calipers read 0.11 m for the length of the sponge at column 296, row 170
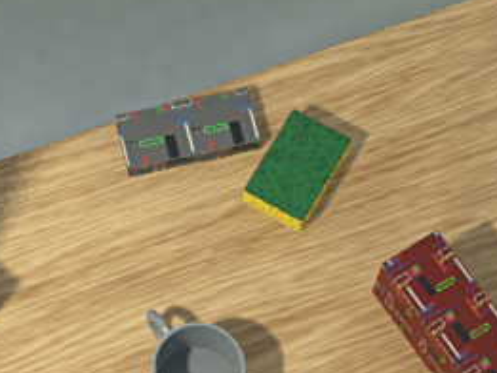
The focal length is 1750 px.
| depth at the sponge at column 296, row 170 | 1.75 m |
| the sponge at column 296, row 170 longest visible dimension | 0.11 m |
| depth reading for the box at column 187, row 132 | 1.78 m |
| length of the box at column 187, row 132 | 0.14 m |
